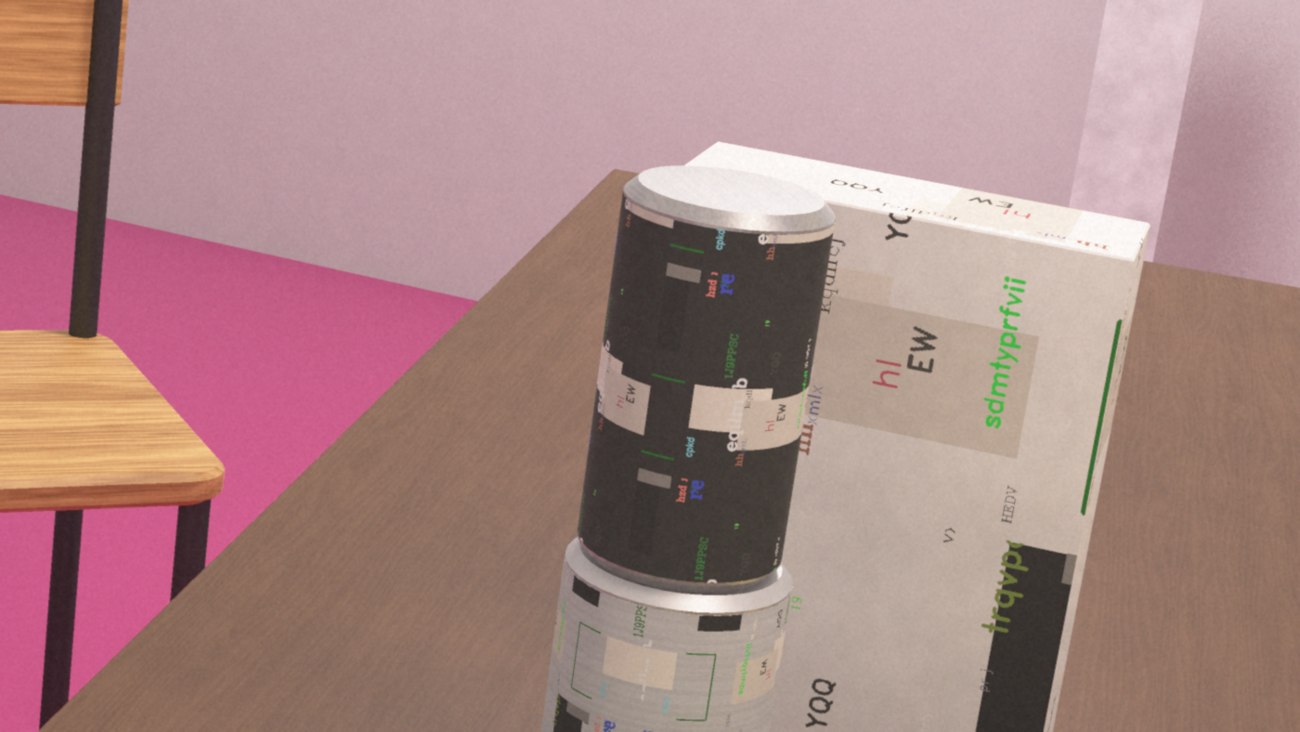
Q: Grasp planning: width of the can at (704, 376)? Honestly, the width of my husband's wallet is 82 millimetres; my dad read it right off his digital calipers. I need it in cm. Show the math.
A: Depth ≈ 83.8 cm
Edges: (600, 365), (807, 394)
Span in the image = sqrt((807 - 600)^2 + (394 - 365)^2) = 209 px
Focal length ≈ 2710 px
True span = depth * span in the image / focal length = 83.8 * 209 / 2710 = 6.5 cm
